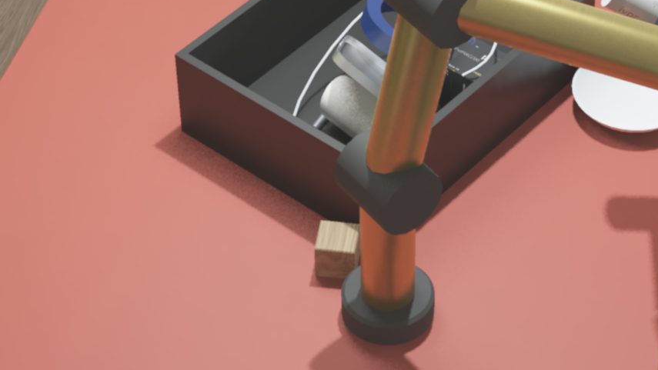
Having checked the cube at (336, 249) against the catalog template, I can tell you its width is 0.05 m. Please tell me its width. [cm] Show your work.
Actual size: about 5.0 cm, as given
So the width is 5.0 cm.
